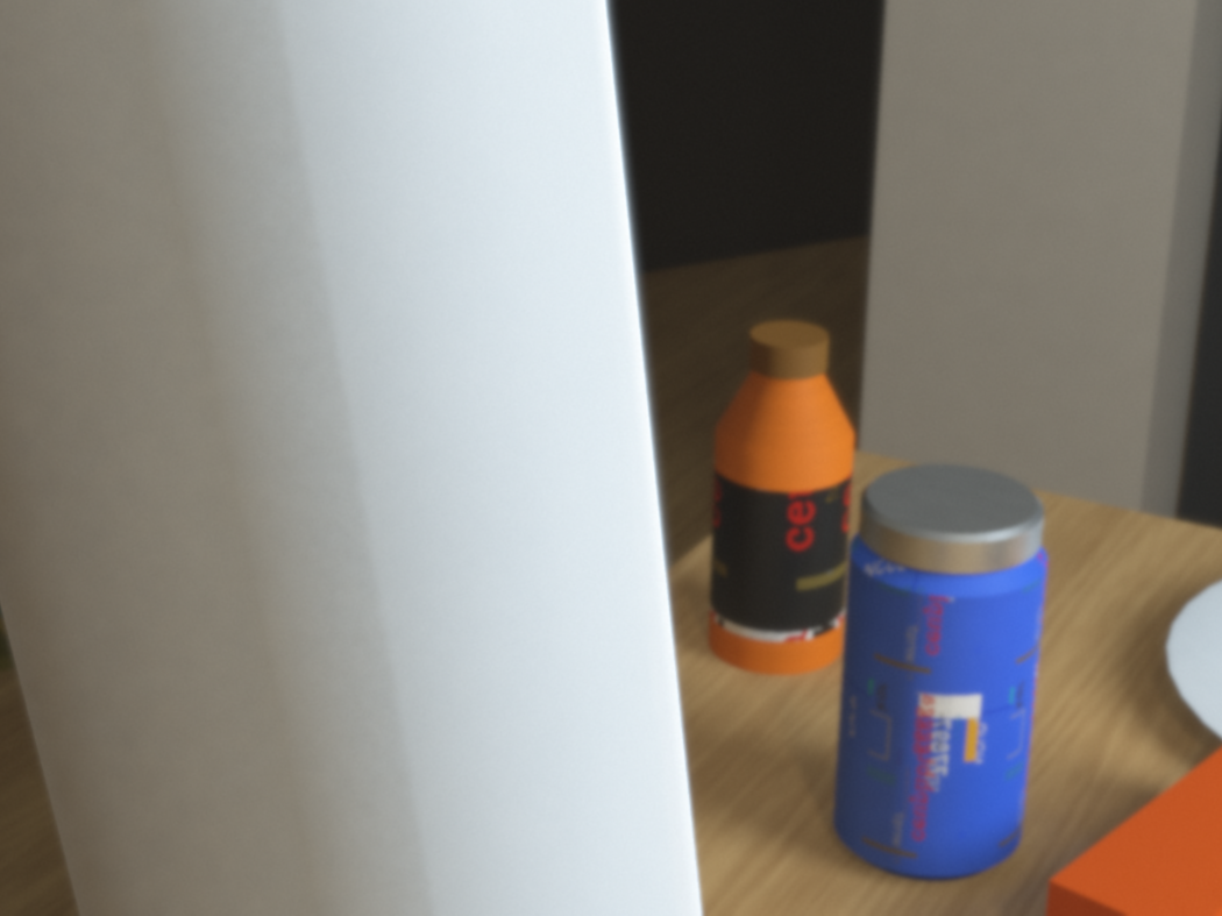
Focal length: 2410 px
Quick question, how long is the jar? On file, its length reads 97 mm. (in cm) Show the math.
True span ≈ 9.7 cm (as stated)
There's nothing to calculate: the length is 9.7 cm.
